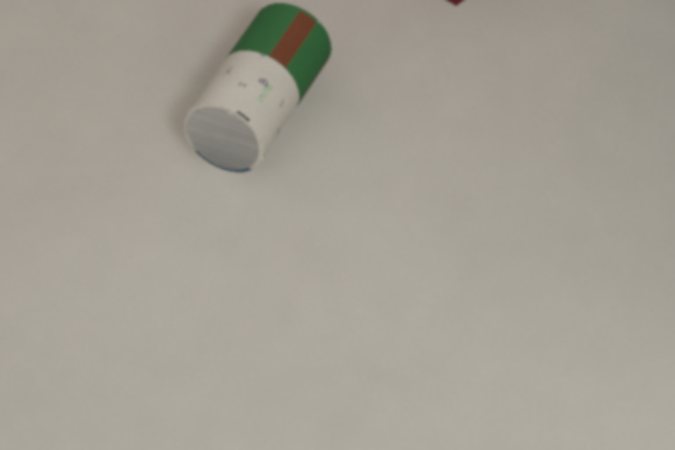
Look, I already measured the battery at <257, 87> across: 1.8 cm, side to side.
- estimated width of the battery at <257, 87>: 1.8 cm
